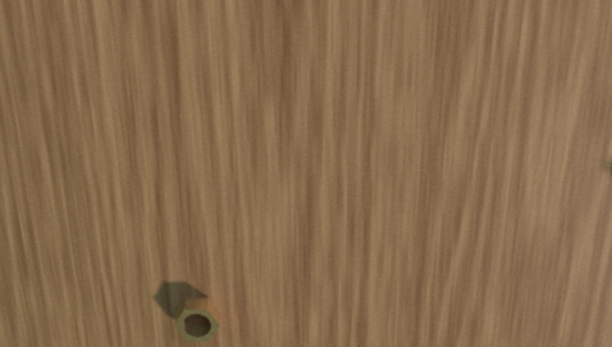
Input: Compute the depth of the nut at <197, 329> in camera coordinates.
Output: Approx. 217 mm.
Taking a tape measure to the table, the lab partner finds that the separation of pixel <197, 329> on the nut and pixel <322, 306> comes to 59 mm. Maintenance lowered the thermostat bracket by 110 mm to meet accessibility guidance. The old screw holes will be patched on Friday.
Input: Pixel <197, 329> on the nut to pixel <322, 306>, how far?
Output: 59 mm.
